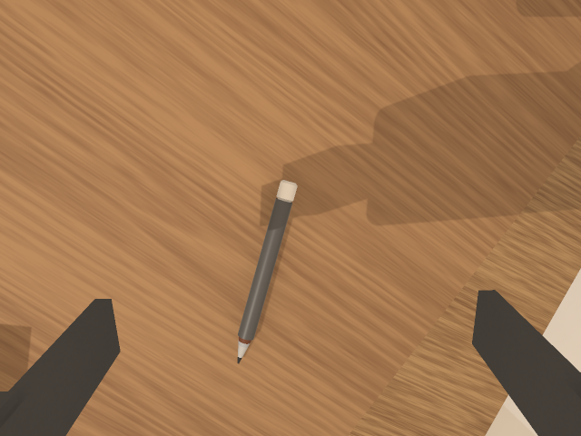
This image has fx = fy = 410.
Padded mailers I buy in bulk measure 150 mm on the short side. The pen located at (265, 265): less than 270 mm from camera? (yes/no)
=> Yes.
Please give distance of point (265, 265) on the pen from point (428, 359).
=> ~100 mm
